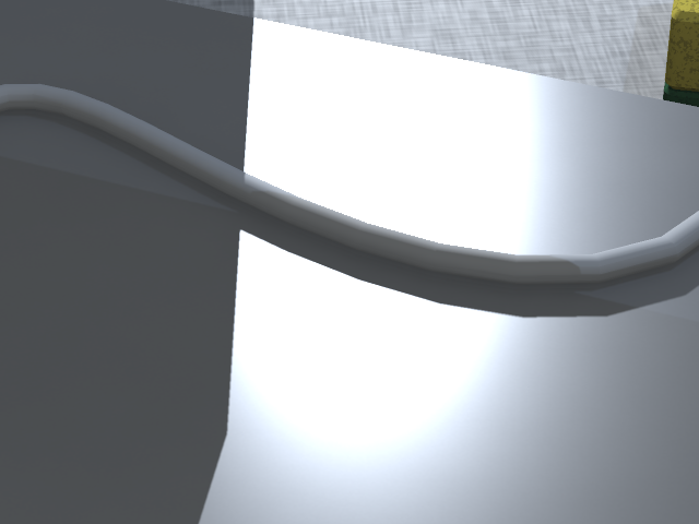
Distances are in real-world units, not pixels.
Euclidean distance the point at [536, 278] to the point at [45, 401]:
4.5 inches
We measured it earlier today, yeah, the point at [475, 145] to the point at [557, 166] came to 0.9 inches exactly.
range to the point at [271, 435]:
16.8 inches
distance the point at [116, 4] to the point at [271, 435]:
7.8 inches
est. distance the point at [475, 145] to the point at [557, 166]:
0.9 inches
